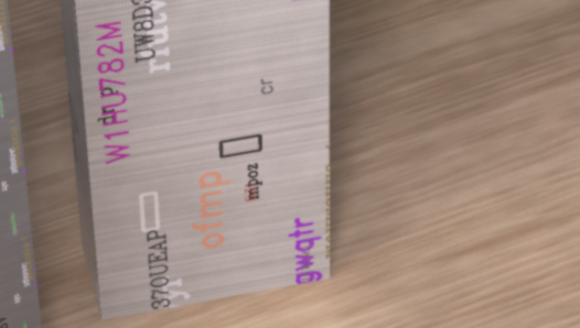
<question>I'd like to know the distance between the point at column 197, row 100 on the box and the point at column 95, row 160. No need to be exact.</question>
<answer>approx. 0.04 m</answer>
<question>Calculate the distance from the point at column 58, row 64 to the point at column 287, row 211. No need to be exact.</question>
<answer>approx. 0.16 m</answer>
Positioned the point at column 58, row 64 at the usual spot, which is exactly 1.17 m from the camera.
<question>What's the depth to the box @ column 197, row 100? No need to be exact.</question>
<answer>approx. 1.01 m</answer>
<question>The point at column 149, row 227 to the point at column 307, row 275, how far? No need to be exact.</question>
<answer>approx. 0.07 m</answer>
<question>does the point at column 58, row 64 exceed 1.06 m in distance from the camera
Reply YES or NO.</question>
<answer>YES</answer>
